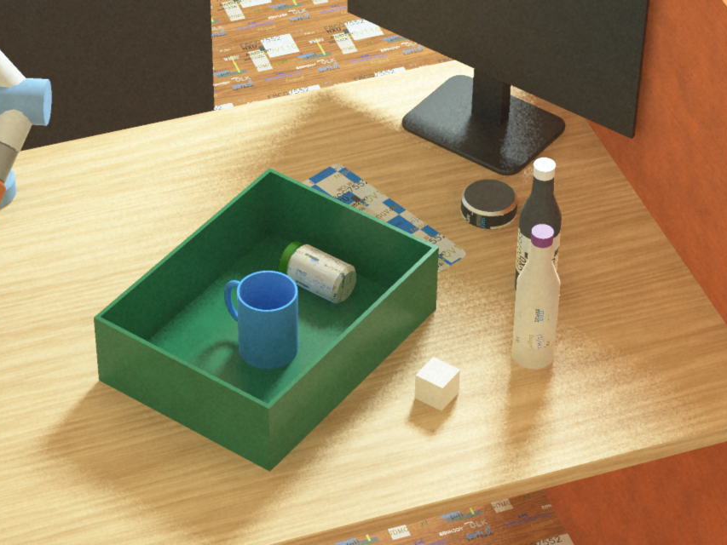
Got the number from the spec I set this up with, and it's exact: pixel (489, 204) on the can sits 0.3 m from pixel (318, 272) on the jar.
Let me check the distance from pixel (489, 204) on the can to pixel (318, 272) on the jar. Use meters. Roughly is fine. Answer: 0.3
